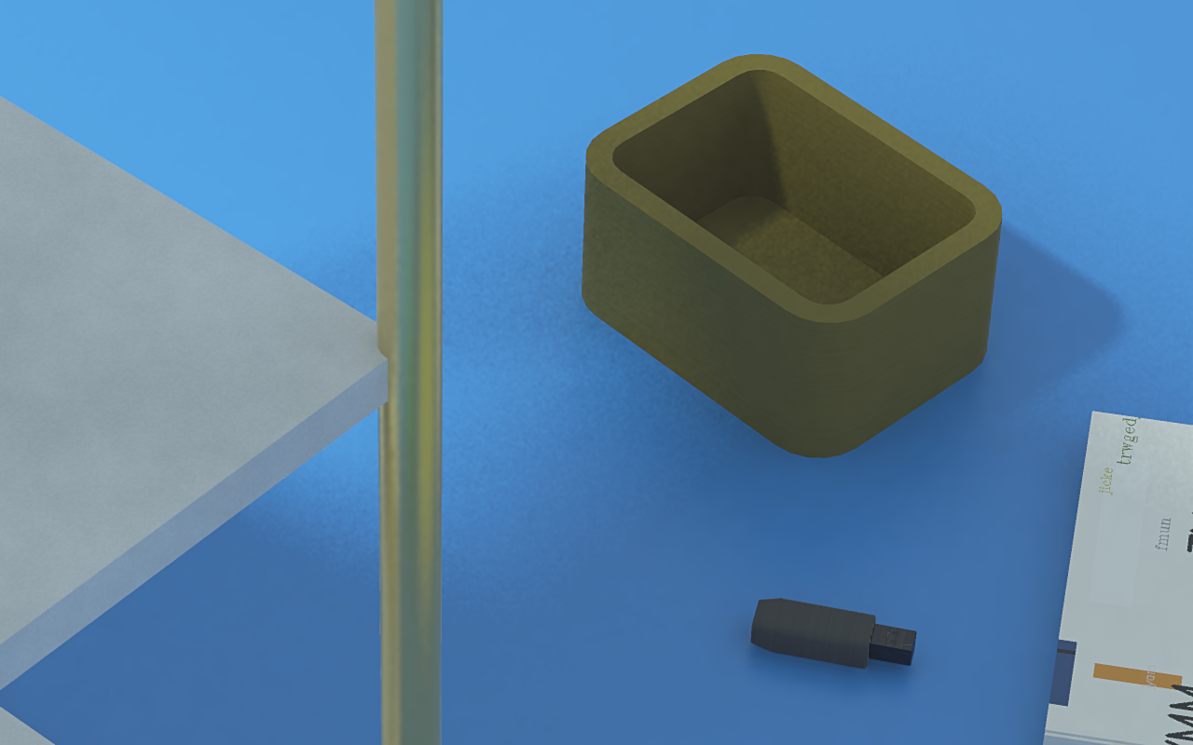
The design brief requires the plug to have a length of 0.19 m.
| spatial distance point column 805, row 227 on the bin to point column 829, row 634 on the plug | 0.19 m |
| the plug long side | 0.05 m |
